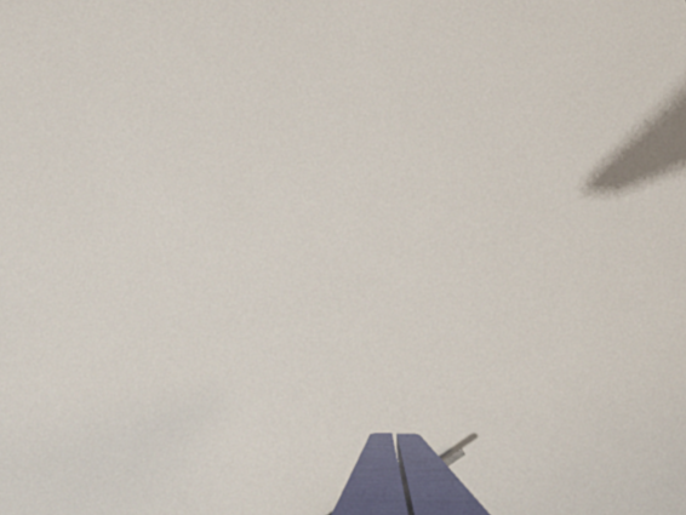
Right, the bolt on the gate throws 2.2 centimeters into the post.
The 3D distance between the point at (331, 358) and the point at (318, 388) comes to 1.4 centimeters.
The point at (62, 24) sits 21.4 centimeters from the camera.
